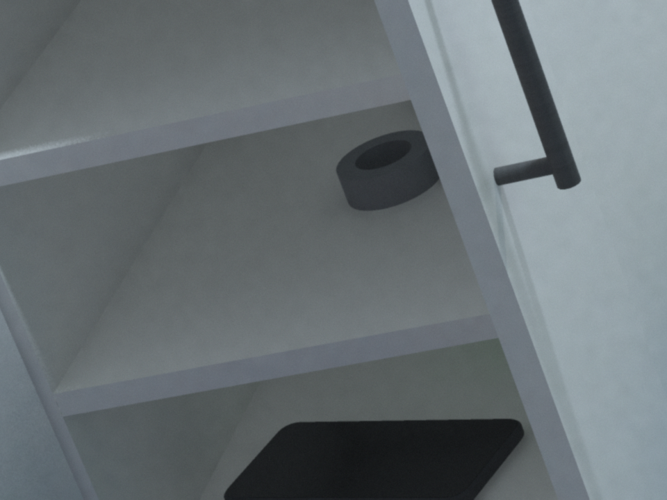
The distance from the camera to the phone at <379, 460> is 180 centimetres.
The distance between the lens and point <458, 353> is 190 centimetres.
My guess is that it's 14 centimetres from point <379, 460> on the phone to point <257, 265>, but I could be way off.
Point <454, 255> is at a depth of 170 centimetres.
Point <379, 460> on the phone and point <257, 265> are 13 centimetres apart.
